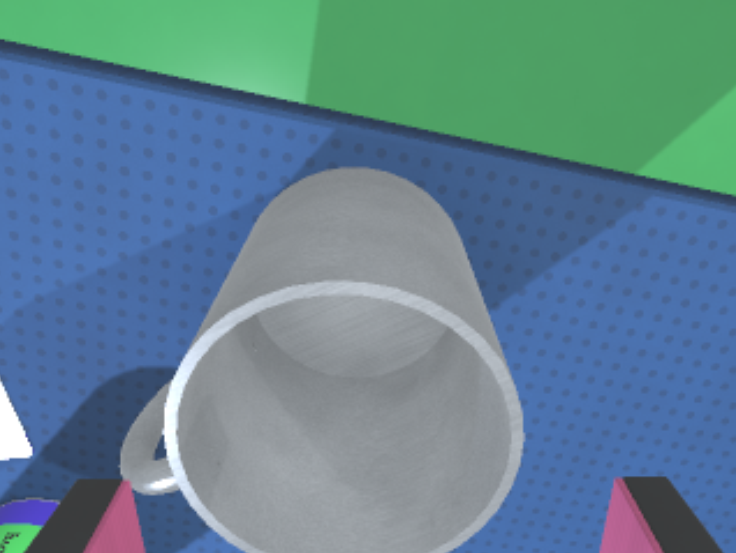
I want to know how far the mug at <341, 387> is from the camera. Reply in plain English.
The camera is 263 mm from the mug at <341, 387>.
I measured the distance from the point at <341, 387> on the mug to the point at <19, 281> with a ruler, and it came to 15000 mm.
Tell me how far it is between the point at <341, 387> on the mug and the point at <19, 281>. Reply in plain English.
About 131 mm, going by the photo. Is 15000 mm a typo?
